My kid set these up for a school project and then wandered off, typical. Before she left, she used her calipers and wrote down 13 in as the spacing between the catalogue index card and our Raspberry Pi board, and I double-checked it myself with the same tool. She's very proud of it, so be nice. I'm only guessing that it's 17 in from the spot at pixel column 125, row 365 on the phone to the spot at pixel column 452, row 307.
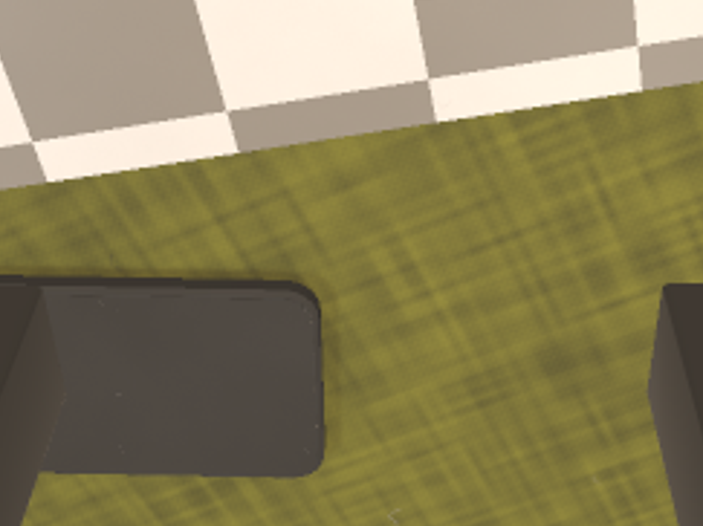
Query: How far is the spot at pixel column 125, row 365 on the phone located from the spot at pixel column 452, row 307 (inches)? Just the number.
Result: 3.8
